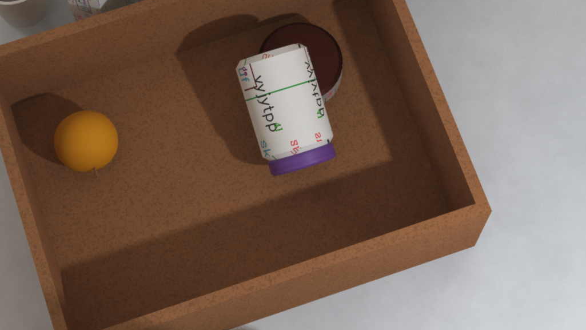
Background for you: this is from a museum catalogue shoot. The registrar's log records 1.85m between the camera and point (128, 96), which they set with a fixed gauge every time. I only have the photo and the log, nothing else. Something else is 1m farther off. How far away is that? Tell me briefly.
That comes to 2.85m.

